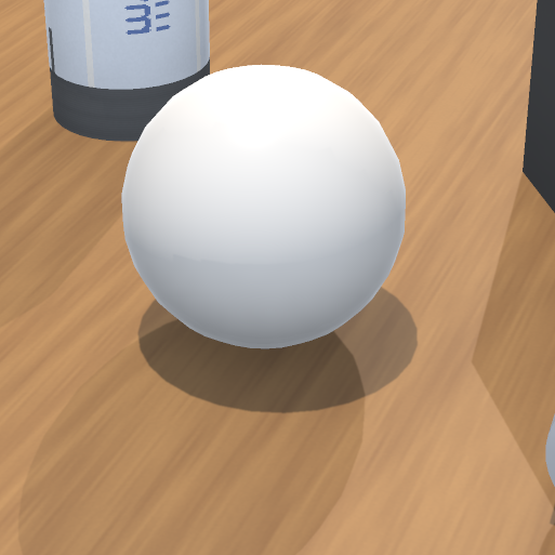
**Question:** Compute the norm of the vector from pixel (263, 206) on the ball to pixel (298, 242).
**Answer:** 0.9 cm

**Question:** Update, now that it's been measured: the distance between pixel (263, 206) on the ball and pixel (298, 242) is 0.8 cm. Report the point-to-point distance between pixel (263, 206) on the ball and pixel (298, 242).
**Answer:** 0.8 cm

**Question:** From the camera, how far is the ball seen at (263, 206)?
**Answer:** 22.9 cm

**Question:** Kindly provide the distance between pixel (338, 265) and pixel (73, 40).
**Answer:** 11.6 cm

